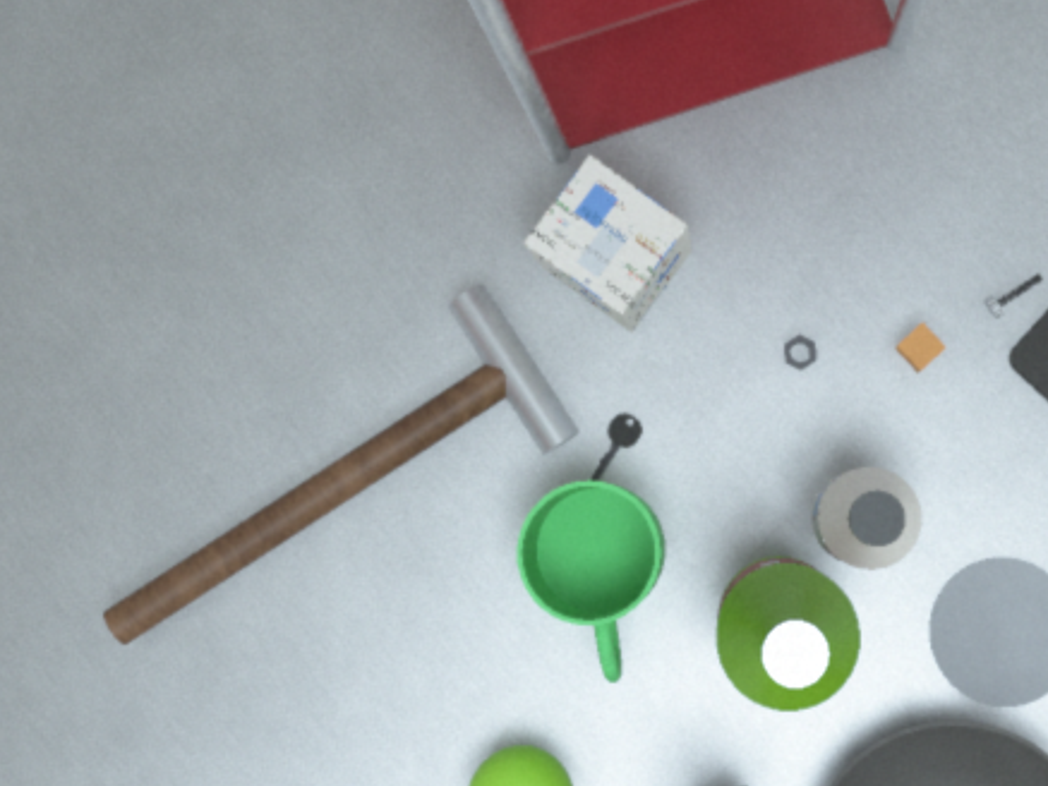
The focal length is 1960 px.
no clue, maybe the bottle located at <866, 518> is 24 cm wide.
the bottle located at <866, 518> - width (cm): 5.8
